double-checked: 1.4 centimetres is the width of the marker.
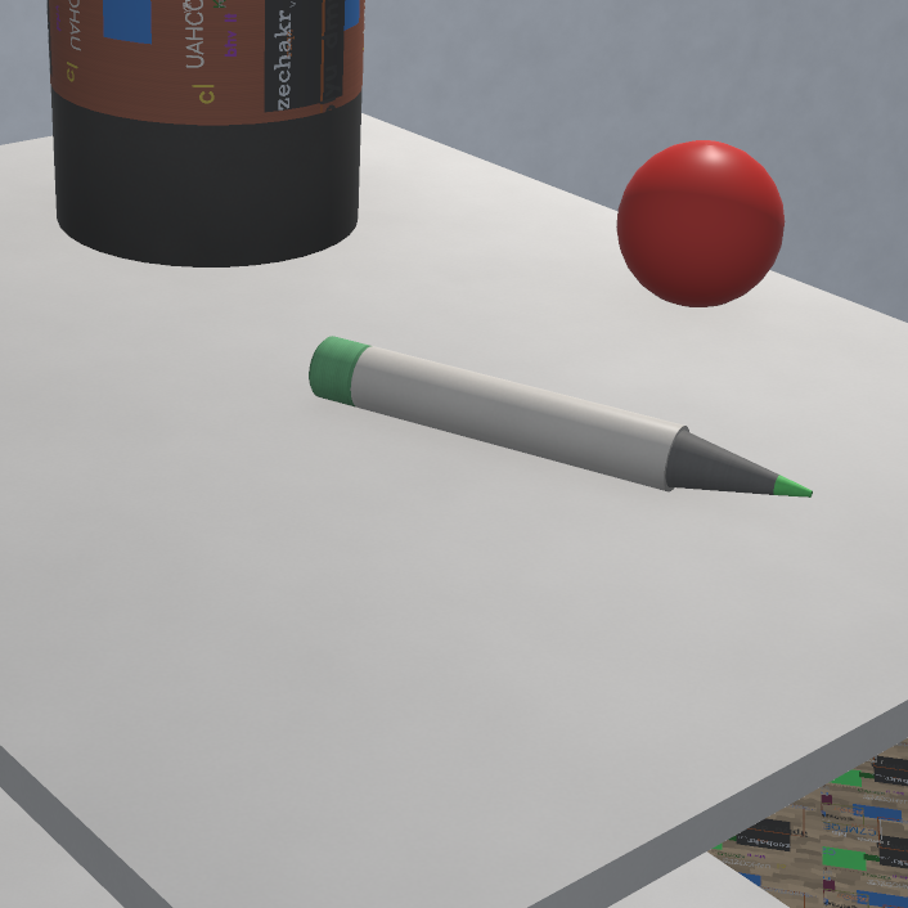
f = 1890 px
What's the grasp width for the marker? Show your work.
True size ≈ 1.4 cm (given)
Answer: 1.4 cm
